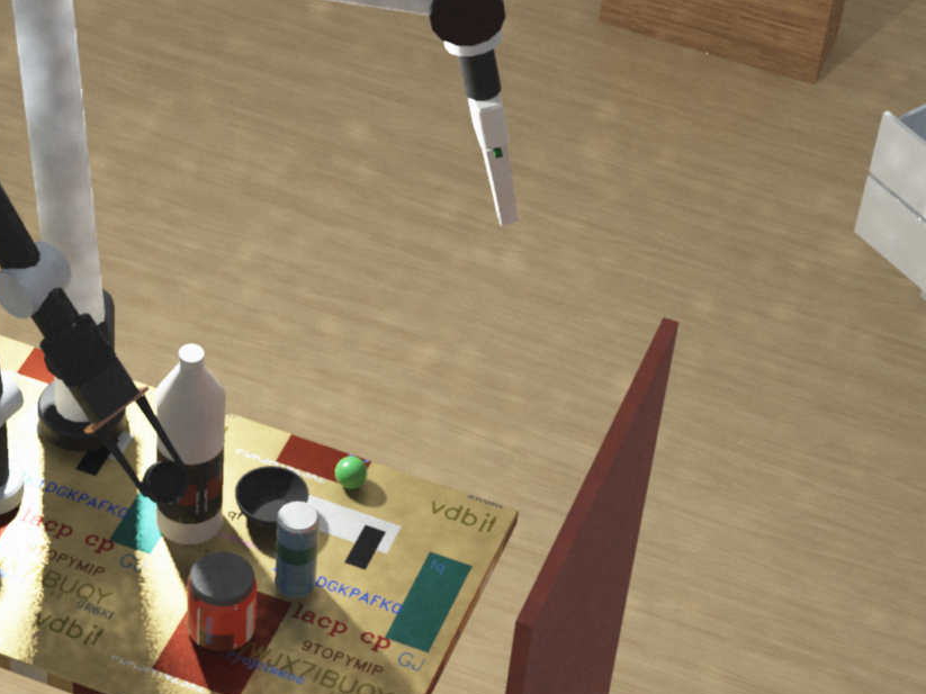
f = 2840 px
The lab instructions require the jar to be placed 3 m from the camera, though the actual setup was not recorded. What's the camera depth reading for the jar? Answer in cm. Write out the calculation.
True size ≈ 12.5 cm
Opposite edges: (221, 551), (221, 650)
Apparent size = 650 − 551 = 99 px
Depth = focal length × true size ÷ apparent size = 2840 × 12.5 ÷ 99 = 358.6 cm
